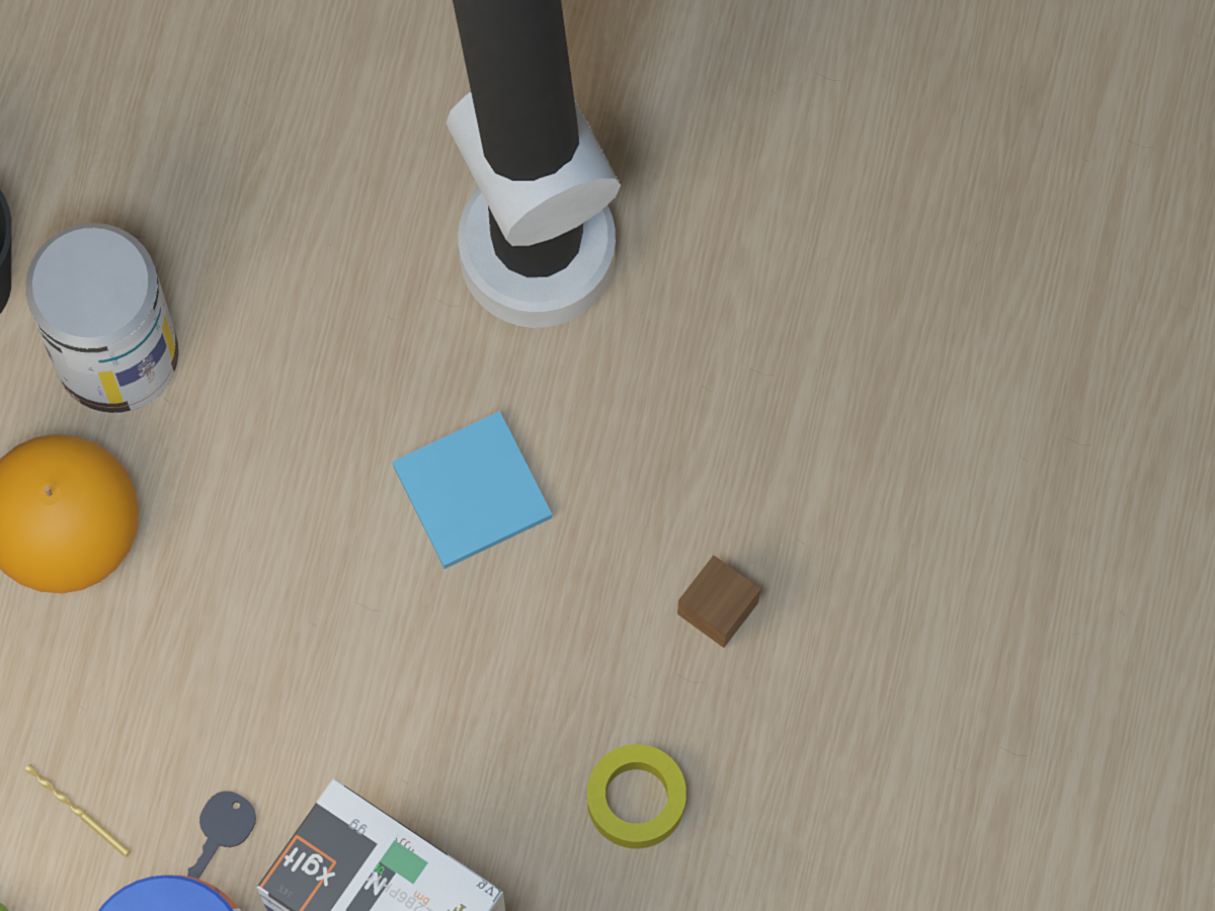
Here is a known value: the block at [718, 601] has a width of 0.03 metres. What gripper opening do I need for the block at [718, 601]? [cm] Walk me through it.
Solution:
Real span = 3.0 cm (given)
Answer: 3.0 cm
